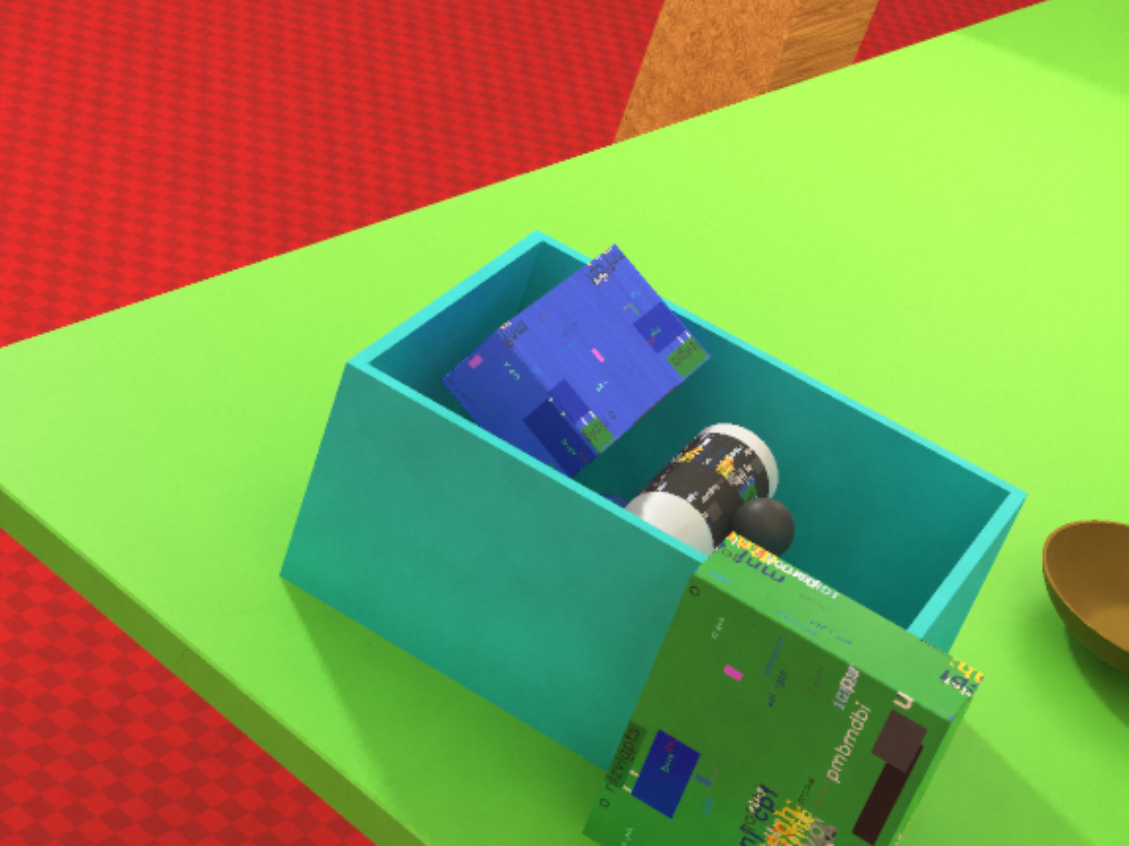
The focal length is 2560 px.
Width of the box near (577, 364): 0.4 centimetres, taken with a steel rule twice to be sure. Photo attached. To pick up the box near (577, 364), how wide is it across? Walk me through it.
0.4 centimetres can't be right, so I'll go by the picture.
Distance ~ 160.8 cm
Edge pixels: (525, 308), (626, 429)
Span in the image = sqrt((626 - 525)**2 + (429 - 308)**2) = 158 px
True span = distance * span in the image / focal length = 160.8 * 158 / 2560 = 9.9 cm
